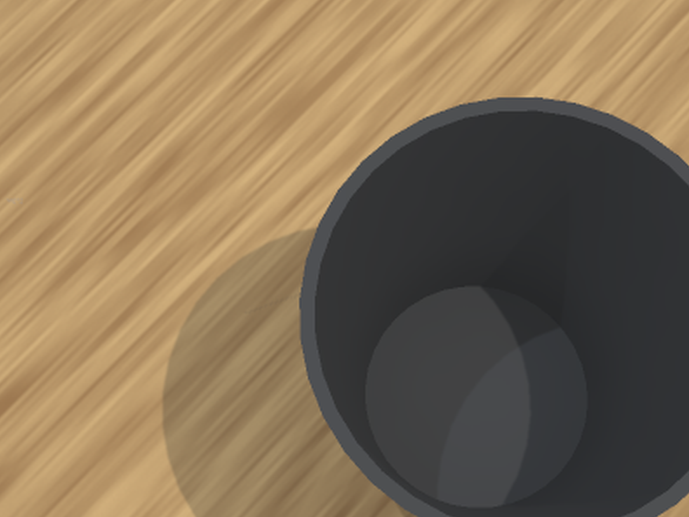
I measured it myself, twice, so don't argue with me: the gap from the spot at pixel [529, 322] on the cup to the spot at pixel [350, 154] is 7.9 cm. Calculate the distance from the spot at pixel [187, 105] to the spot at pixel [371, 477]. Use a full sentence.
The distance from the spot at pixel [187, 105] to the spot at pixel [371, 477] is 19 cm.
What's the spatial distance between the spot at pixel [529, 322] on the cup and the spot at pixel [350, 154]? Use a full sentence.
A string stretched from the spot at pixel [529, 322] on the cup to the spot at pixel [350, 154] would measure 7.9 cm.
